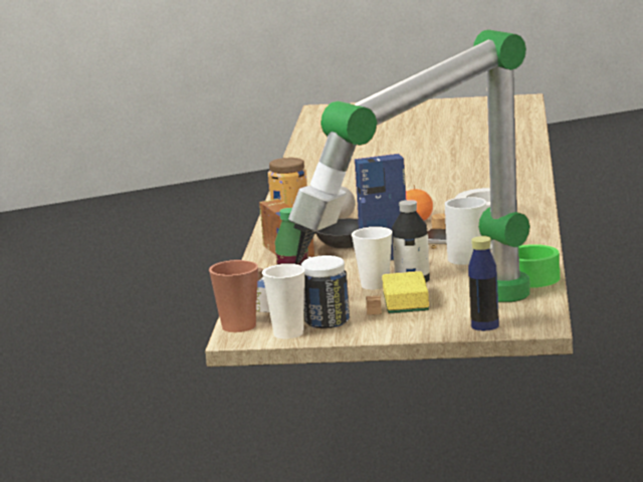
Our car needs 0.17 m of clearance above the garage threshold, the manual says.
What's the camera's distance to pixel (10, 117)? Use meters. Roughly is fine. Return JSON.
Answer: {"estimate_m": 6.3}
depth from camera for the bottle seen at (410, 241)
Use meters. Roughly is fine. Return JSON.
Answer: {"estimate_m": 3.3}
